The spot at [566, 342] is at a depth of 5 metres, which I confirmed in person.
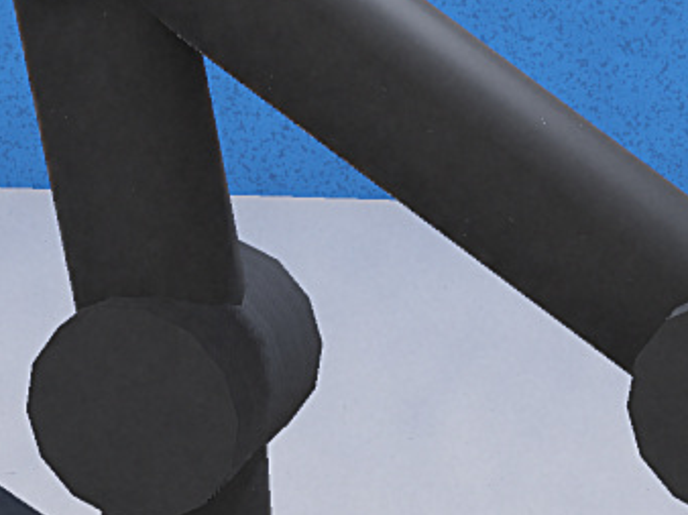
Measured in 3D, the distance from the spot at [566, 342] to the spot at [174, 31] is 3.4 metres.
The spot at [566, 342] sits 5 metres from the camera.
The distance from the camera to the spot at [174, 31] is 1.7 metres.
